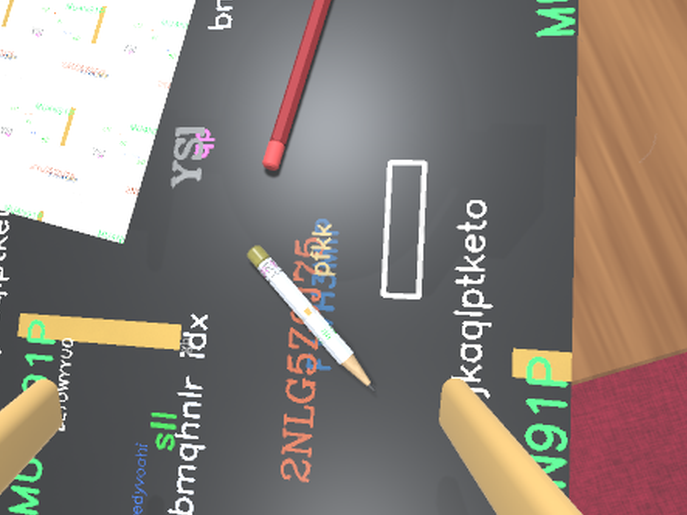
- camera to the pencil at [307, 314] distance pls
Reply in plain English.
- Depth: 19.4 cm.
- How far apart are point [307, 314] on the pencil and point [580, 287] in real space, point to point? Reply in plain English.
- roughly 11.6 cm
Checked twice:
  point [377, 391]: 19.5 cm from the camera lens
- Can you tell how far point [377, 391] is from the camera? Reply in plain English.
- The depth is 19.5 cm.
